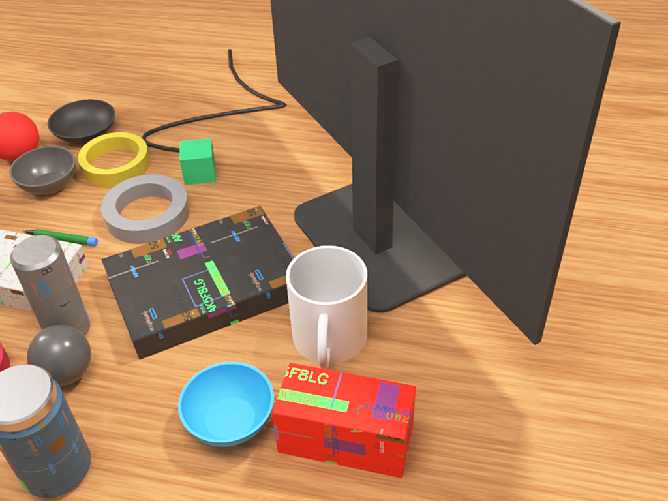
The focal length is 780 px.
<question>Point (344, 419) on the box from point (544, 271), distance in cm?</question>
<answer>23.2</answer>
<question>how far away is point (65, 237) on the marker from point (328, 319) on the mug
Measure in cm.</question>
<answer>41.3</answer>
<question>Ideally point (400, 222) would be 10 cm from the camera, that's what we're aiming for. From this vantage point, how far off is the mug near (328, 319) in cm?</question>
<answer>81.1</answer>
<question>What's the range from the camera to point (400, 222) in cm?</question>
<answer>102</answer>
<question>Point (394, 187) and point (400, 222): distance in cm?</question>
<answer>10.9</answer>
